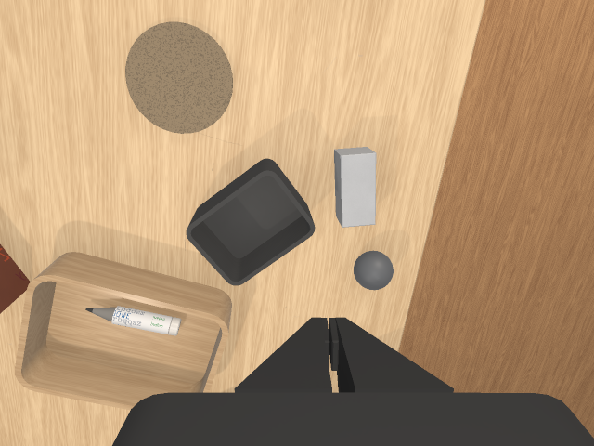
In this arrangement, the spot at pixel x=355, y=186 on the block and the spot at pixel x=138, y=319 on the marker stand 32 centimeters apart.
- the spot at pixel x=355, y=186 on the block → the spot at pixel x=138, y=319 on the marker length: 32 centimeters
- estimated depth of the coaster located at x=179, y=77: 42.9 centimeters
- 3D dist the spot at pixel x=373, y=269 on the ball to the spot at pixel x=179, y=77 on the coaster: 31.3 centimeters
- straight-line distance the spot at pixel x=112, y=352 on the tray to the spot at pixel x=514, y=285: 162.4 centimeters
